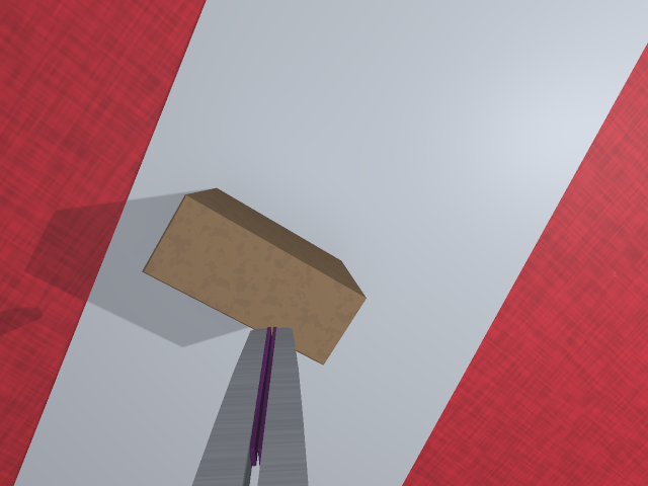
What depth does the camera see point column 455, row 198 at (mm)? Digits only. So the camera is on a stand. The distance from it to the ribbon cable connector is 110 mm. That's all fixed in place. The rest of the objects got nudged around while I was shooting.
227
